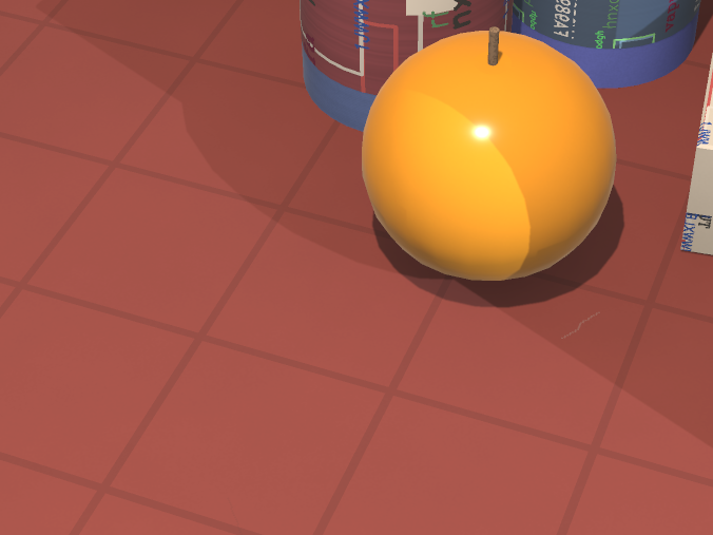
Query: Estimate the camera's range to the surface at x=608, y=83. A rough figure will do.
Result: 51 cm
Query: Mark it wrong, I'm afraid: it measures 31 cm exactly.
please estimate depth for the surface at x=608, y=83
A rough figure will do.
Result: 31 cm
